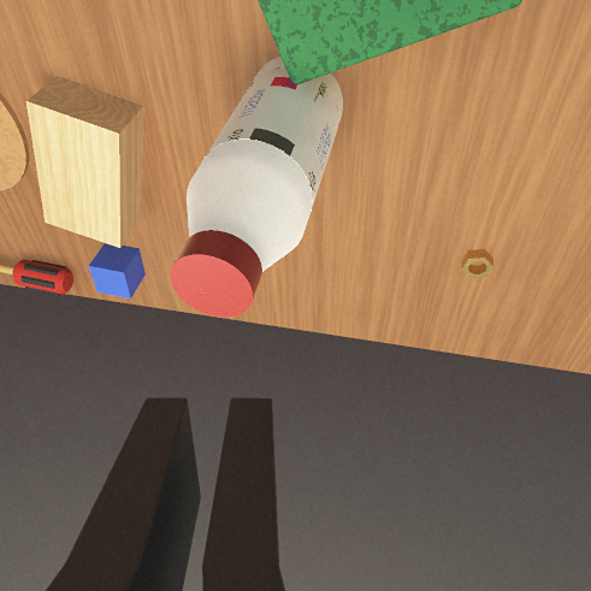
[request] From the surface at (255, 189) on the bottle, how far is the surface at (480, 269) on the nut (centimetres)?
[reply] They're about 19 centimetres apart.
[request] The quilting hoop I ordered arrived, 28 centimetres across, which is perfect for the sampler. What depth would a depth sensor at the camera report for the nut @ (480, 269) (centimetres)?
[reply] Maybe 32 centimetres.
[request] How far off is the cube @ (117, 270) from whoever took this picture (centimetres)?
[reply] About 36 centimetres.
